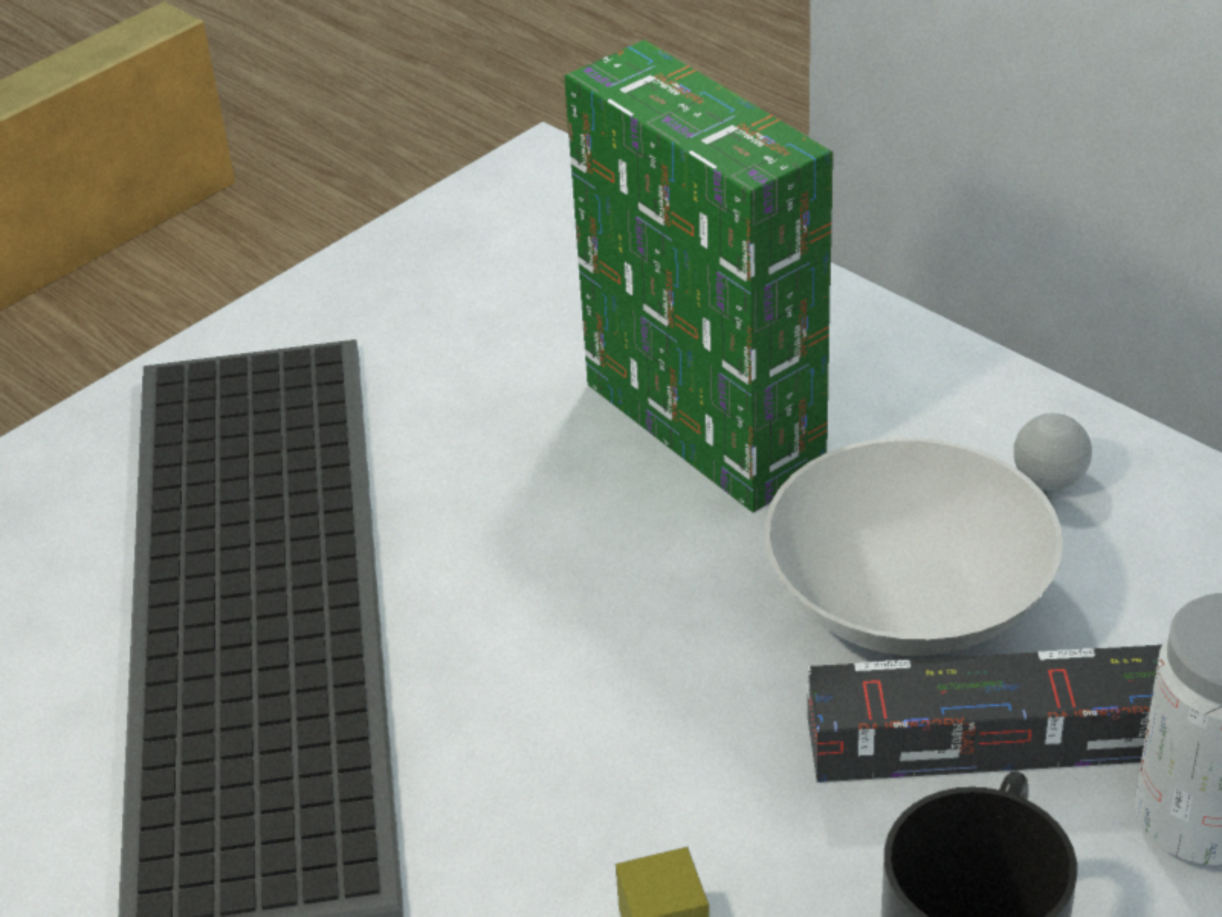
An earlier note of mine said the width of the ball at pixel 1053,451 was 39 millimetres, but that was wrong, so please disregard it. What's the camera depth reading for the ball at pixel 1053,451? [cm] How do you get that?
True span ≈ 4.1 cm
Endpoints: (1023, 425), (1081, 475)
Apparent span = √((1081 − 1023)² + (475 − 425)²) = 77 px
Focal length ≈ 2140 px
Distance from the camera = focal length × true span ÷ apparent span = 2140 × 4.1 ÷ 77 = 113.9 cm
